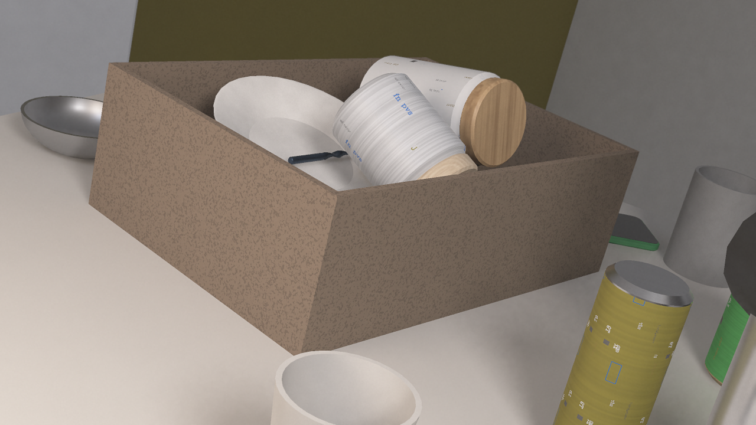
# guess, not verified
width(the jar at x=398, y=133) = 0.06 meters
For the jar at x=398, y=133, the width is 0.07 meters.
